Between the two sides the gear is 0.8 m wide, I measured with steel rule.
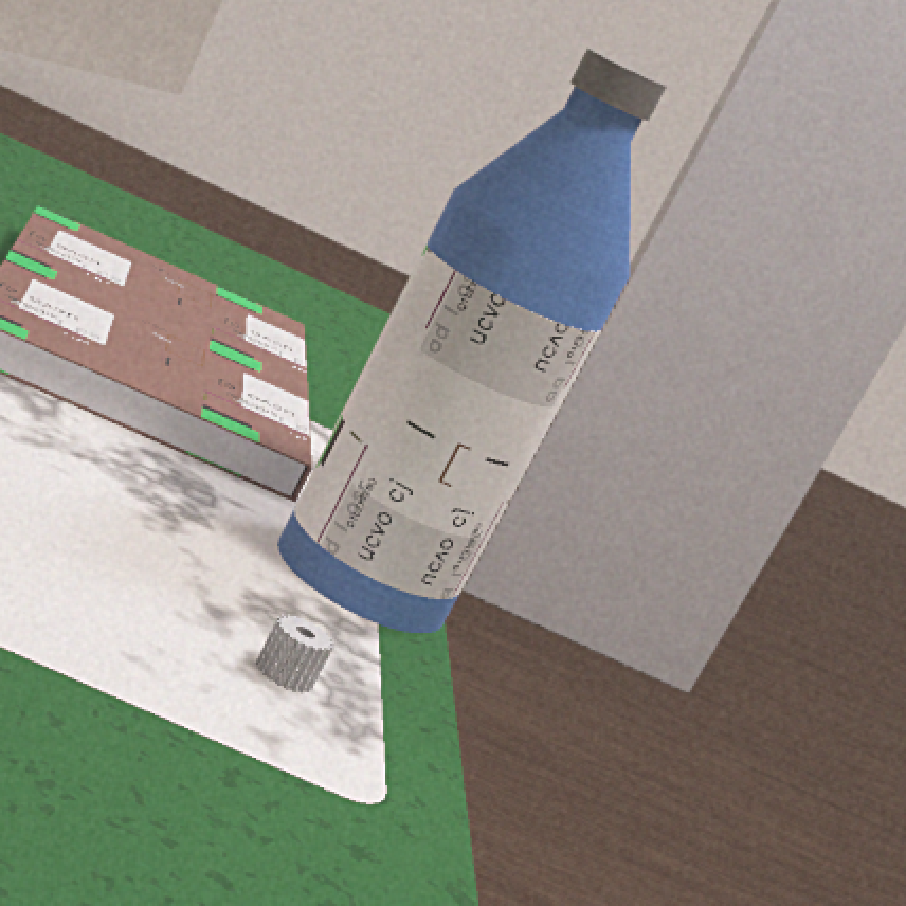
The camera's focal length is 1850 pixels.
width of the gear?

That 0.8 m doesn't fit this picture. I'd estimate 0.8 in.

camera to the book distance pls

about 30.6 in

